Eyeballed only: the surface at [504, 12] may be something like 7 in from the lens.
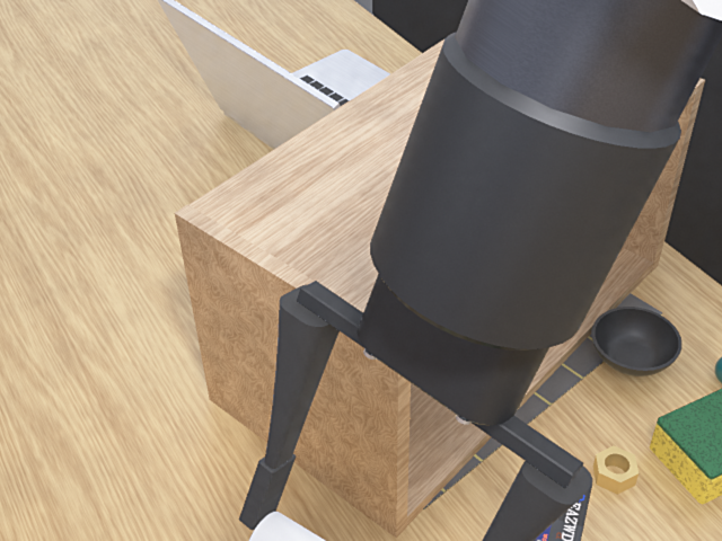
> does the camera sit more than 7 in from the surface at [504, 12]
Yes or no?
Yes.
